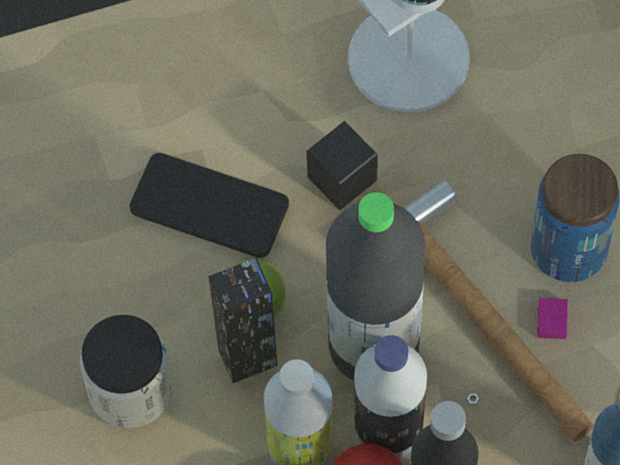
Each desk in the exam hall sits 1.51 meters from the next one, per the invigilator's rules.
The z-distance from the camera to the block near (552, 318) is 2.46 meters.
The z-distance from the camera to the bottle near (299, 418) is 2.29 meters.
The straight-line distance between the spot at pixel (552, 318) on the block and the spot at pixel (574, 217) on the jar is 0.14 meters.
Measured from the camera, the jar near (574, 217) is 2.36 meters away.
